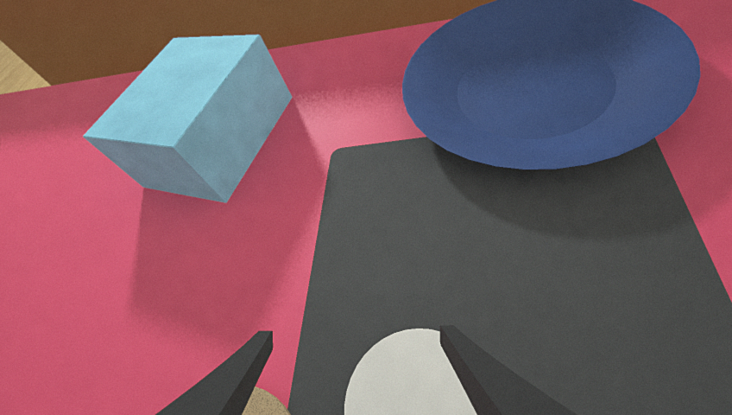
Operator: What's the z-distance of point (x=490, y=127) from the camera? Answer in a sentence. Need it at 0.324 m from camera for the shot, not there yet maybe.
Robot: The camera is 0.319 m from point (x=490, y=127).
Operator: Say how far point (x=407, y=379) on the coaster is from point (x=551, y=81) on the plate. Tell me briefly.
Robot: About 0.268 m apart.
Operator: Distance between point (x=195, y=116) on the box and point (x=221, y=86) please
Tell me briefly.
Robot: Approximately 0.038 m.
